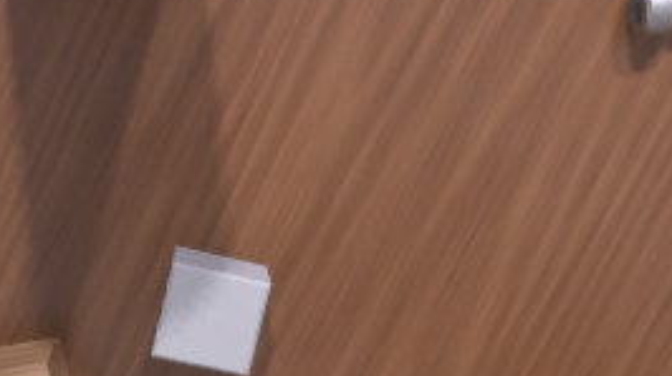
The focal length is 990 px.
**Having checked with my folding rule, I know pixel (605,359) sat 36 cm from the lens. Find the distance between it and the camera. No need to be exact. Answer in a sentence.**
Seen from the camera, pixel (605,359) lies at a depth of 36 cm.

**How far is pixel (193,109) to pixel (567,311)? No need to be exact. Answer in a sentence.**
As the crow flies, pixel (193,109) to pixel (567,311) is 15 cm.

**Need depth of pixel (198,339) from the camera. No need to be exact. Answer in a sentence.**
The distance between the lens and pixel (198,339) is 31 cm.

